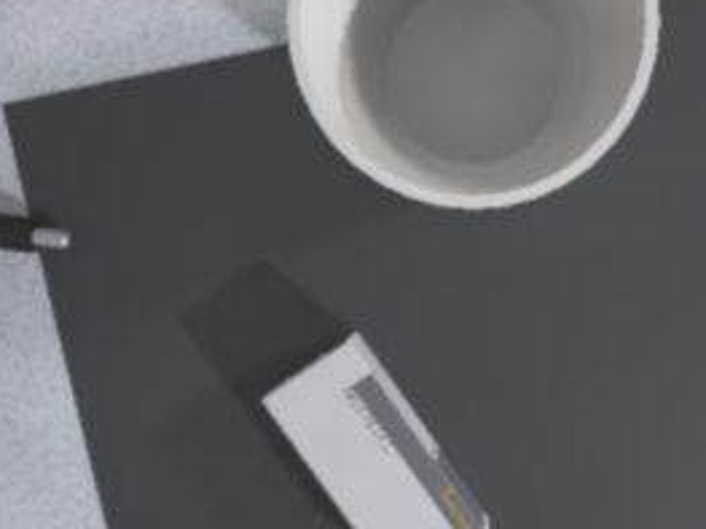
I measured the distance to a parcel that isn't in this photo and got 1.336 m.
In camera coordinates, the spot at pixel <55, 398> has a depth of 0.344 m.
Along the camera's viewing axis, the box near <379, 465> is 0.306 m out.
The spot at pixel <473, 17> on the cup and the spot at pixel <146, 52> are 0.107 m apart.
